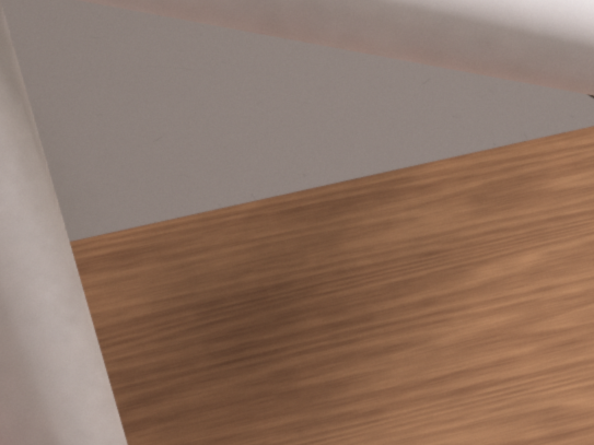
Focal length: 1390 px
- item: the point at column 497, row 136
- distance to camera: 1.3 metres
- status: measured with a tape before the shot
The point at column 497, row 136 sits 1.3 metres from the camera.
